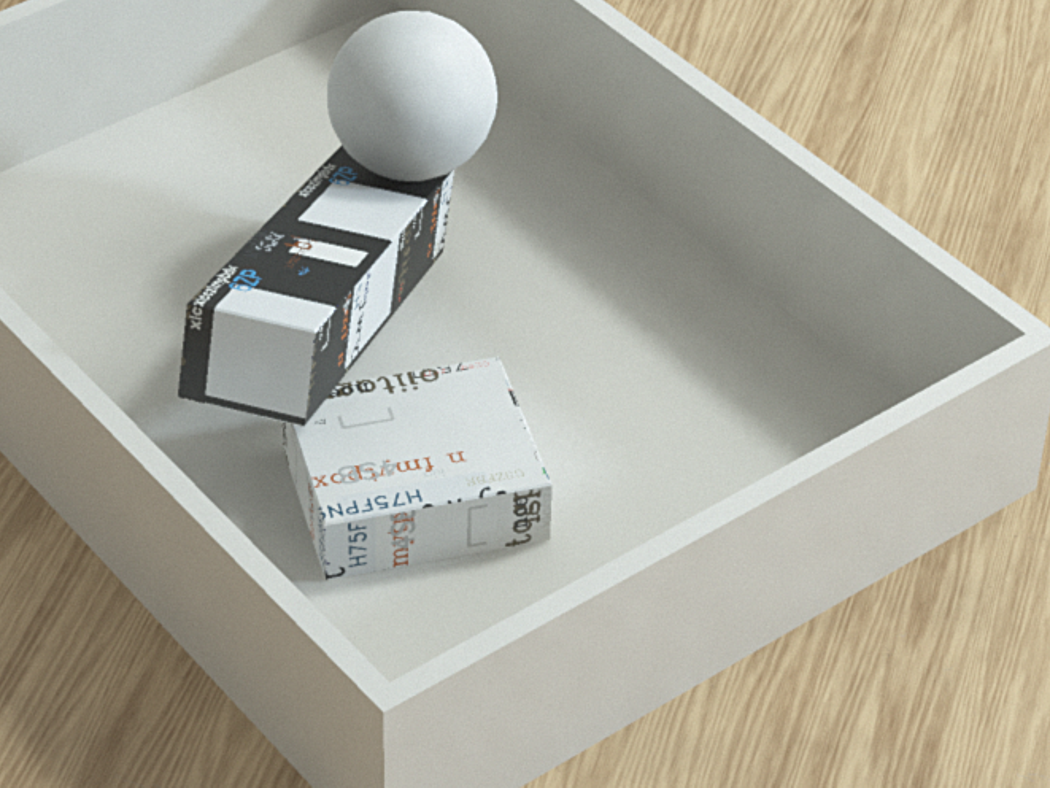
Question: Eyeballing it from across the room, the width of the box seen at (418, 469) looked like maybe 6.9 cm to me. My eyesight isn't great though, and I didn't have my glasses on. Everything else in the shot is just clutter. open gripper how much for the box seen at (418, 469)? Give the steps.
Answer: Distance from the camera ≈ 114.7 cm
Edge pixels: (295, 488), (534, 445)
Span in pixels = sqrt((534 - 295)^2 + (488 - 445)^2) = 243 px
Focal length ≈ 3150 px
True span = distance from the camera * span in pixels / focal length = 114.7 * 243 / 3150 = 8.8 cm
